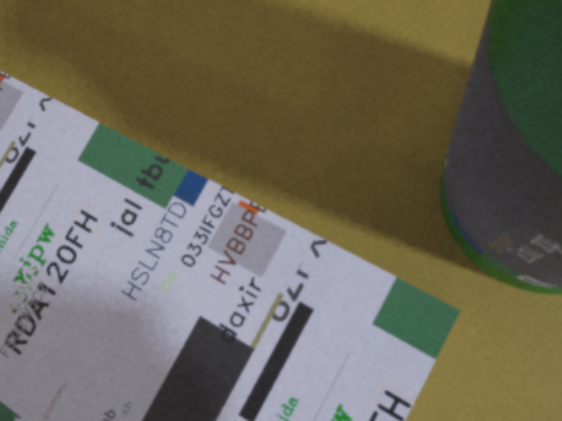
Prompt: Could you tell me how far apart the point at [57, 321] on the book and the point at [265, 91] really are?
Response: 9 centimeters

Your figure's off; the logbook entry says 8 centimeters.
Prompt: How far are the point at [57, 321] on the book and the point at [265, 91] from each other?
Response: 8 centimeters

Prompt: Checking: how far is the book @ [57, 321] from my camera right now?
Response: 13.9 centimeters

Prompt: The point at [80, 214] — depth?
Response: 14.3 centimeters

